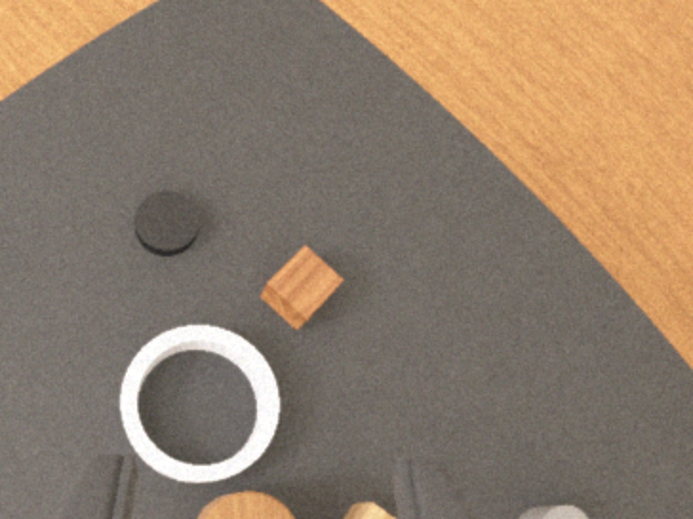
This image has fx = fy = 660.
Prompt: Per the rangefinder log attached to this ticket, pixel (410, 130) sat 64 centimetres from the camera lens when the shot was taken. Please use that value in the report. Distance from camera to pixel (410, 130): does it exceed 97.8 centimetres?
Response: nope

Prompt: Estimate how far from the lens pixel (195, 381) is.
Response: 49.1 centimetres

